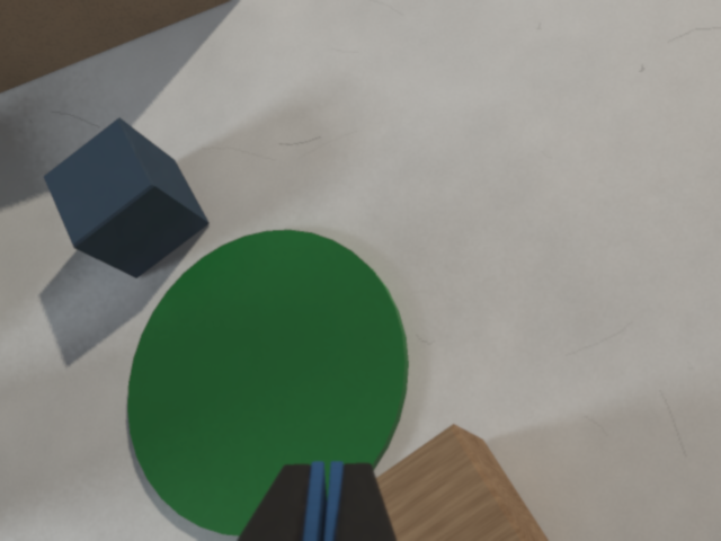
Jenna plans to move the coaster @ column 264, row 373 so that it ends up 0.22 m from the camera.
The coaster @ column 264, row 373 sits 0.247 m from the camera.
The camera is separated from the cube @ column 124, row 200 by 0.252 m.
